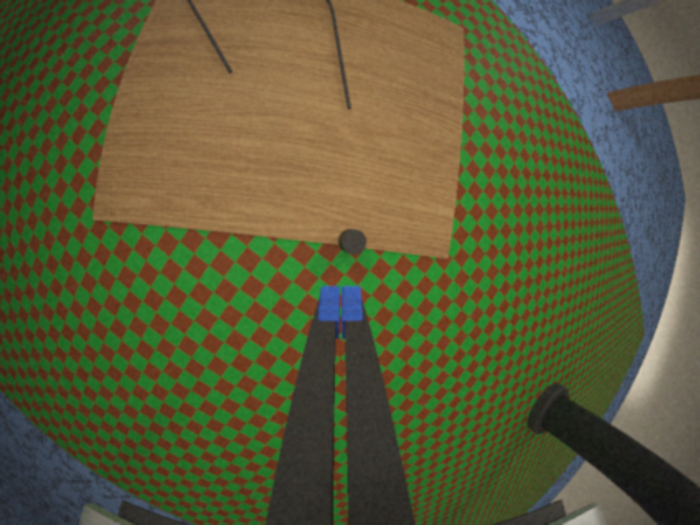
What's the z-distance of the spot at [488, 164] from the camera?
261 mm.
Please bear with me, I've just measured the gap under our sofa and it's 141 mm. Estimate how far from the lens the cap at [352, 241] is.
217 mm.
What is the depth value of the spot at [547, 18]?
1086 mm.
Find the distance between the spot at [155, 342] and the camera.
198 mm.
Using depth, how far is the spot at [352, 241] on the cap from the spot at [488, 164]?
168 mm.
